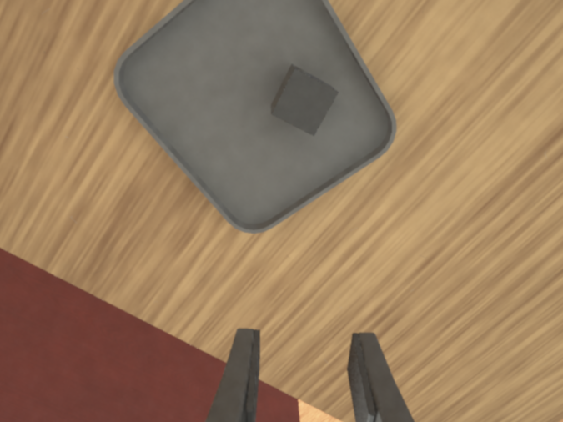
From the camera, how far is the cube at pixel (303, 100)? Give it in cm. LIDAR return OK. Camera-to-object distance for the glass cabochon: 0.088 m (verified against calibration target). Close to 23.2cm.
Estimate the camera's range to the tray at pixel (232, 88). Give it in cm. About 25.6cm.
